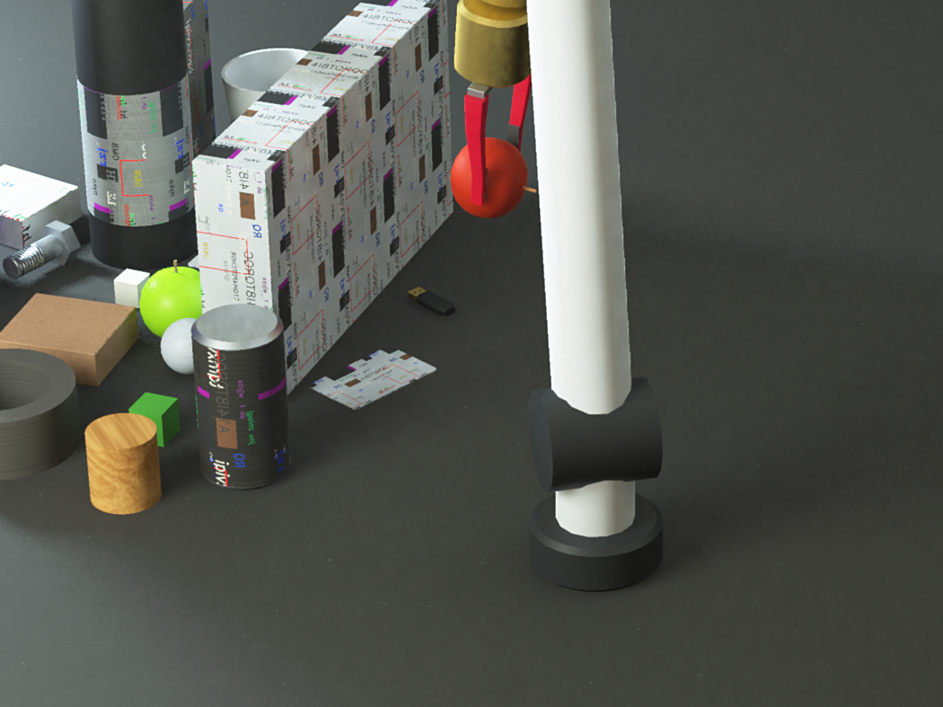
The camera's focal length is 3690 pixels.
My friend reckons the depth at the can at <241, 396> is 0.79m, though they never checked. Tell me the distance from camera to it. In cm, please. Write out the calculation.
True span ≈ 13.5 cm
Opposite edges: (235, 303), (247, 490)
Span in the image = √((247 - 235)² + (490 - 303)²) = 187 px
Depth = focal length · true span / span in the image = 3690 · 13.5 / 187 = 266.4 cm
